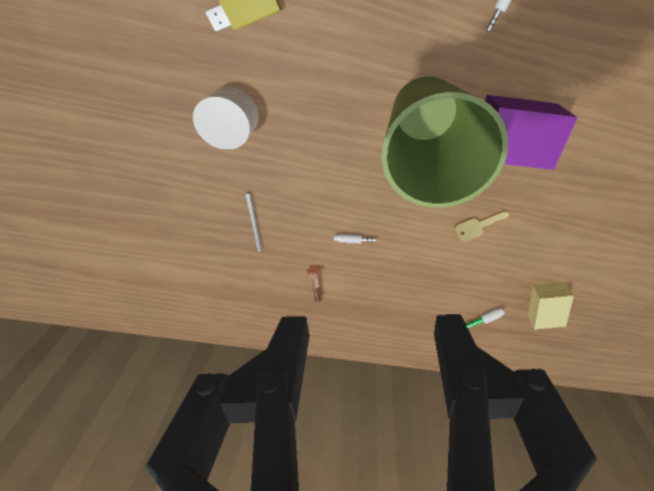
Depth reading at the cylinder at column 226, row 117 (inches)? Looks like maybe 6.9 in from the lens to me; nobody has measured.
9.5
